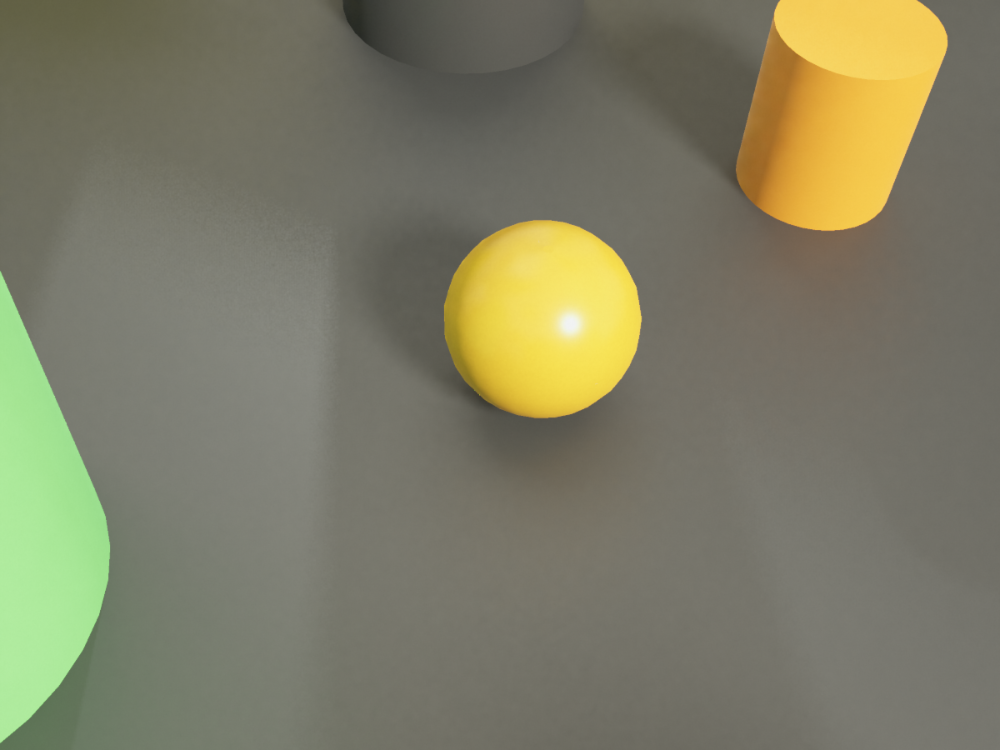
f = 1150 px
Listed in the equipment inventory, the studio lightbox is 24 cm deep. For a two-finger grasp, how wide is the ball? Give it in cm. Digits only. 4.1
